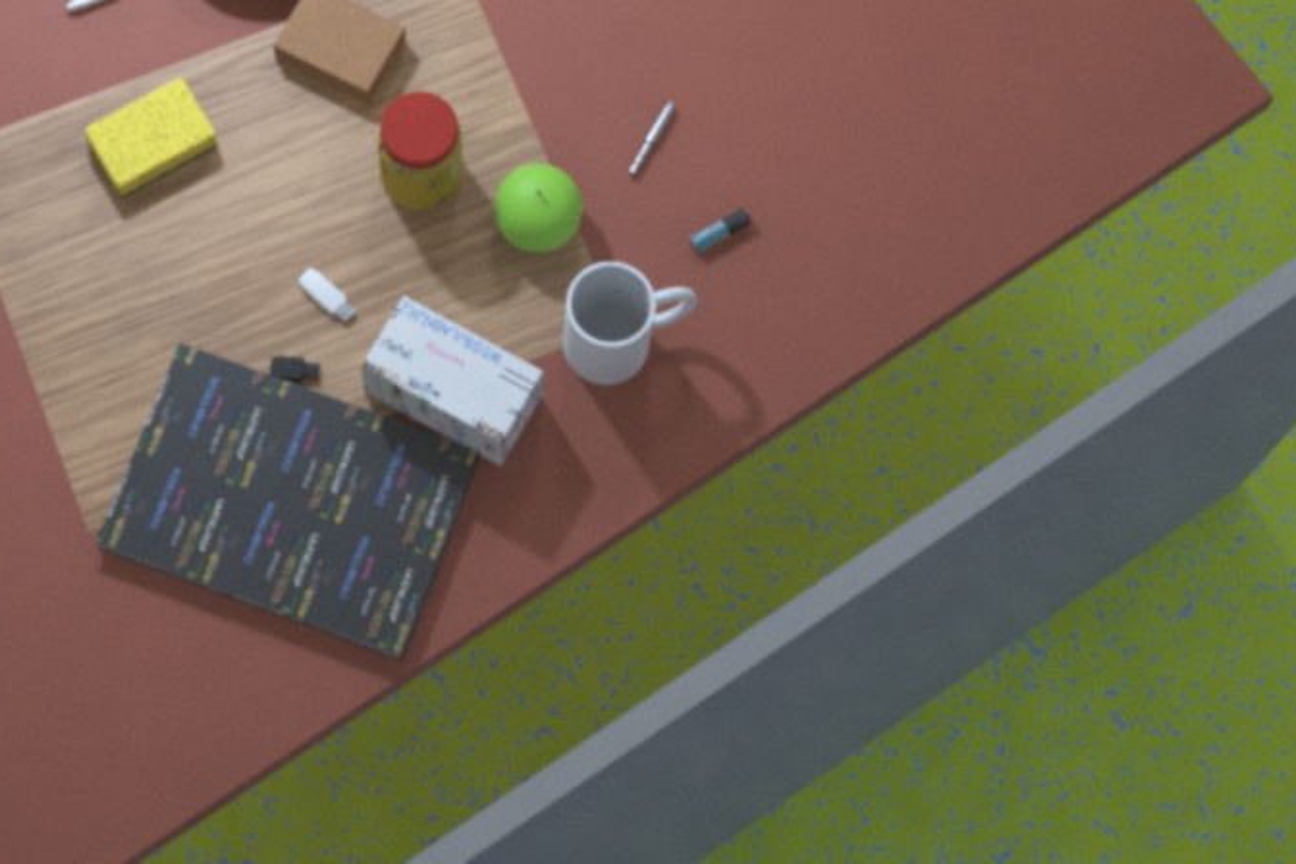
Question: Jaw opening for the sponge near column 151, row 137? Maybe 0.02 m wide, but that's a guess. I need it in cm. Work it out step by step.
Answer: Distance from the camera ≈ 250.6 cm
Opposite edges: (132, 102), (169, 170)
Size in pixels = √((169 − 132)² + (170 − 102)²) = 77 px
Focal length ≈ 3170 px
True size = distance from the camera × size in pixels ÷ focal length = 250.6 × 77 ÷ 3170 = 6.1 cm
